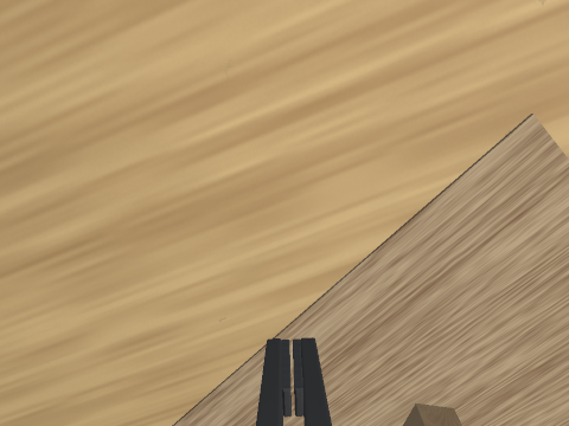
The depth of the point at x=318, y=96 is 0.116 m.
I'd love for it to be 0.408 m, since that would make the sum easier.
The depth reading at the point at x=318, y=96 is 0.116 m.
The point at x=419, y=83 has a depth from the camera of 0.116 m.
